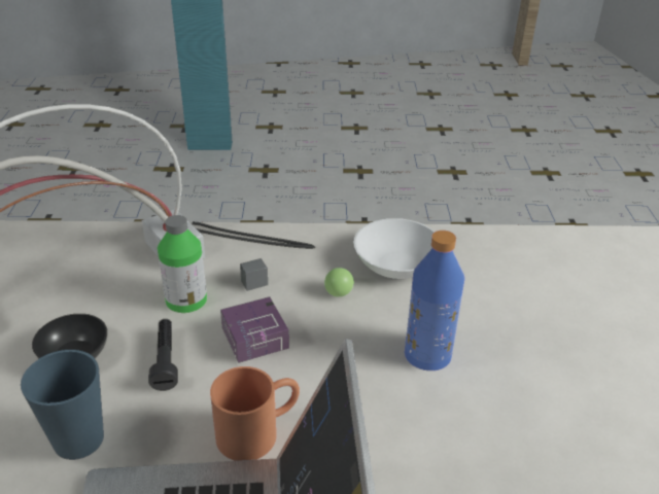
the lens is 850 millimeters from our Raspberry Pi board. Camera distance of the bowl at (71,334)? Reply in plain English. Around 1002 millimeters.
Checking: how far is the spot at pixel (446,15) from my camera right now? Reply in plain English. Close to 3757 millimeters.
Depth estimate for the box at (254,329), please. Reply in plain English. Somewhere near 976 millimeters.
